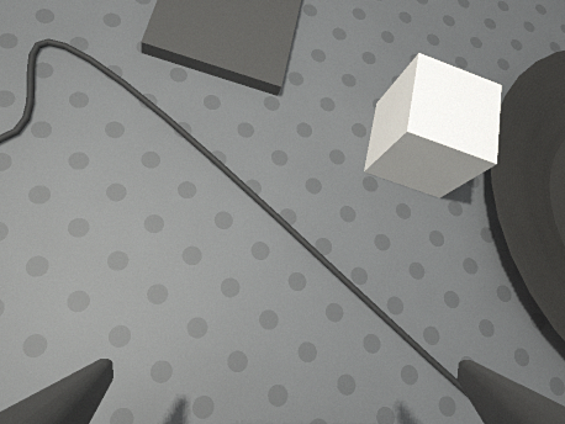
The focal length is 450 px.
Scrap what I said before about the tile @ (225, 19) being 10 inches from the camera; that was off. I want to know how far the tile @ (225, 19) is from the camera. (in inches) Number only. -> 10.4
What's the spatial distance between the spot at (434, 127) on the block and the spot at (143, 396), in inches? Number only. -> 7.4
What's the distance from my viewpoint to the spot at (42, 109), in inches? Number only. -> 9
